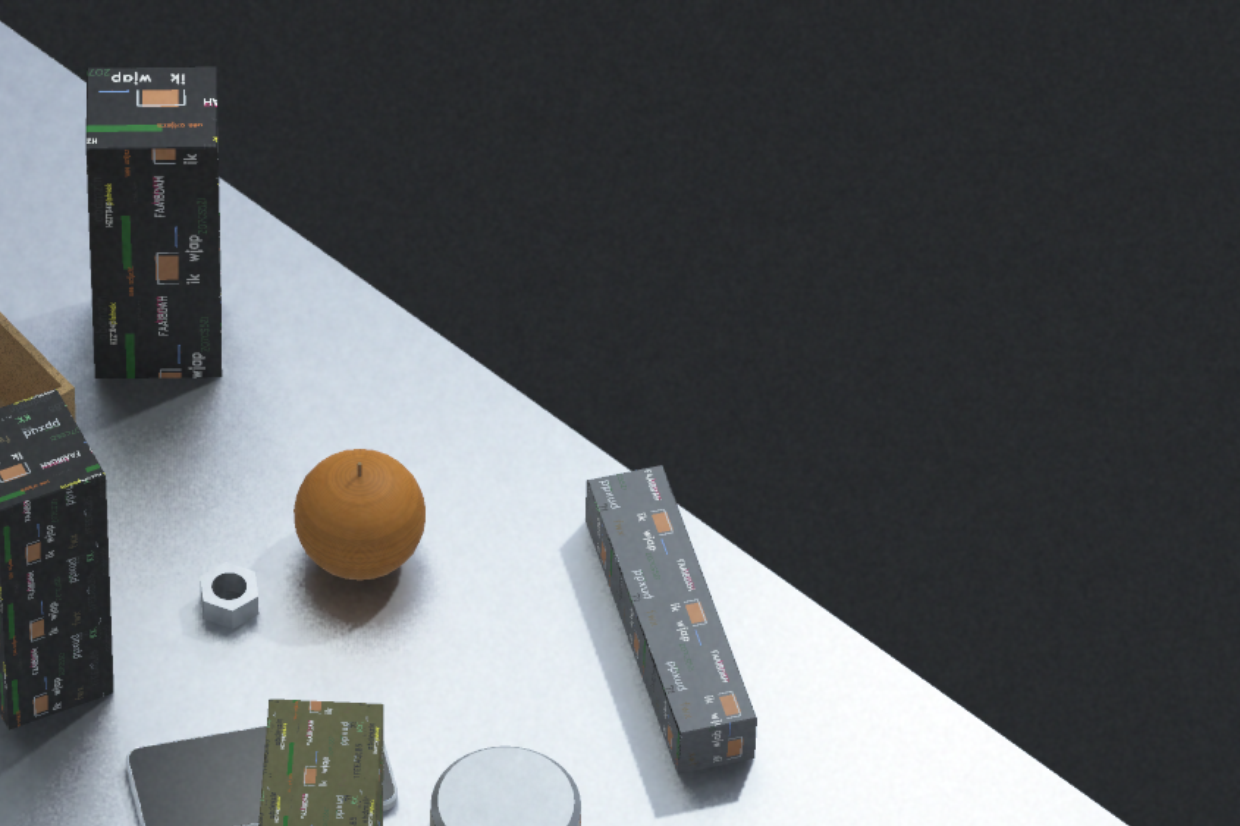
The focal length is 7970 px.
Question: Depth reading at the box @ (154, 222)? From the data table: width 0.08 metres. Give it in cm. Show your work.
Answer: Actual size: about 8.0 cm (as stated)
Opposite edges: (89, 223), (218, 221)
Size in pixels = sqrt((218 - 89)^2 + (223 - 221)^2) = 129 px
Depth = focal length * actual size / size in pixels = 7970 * 8.0 / 129 = 494.3 cm
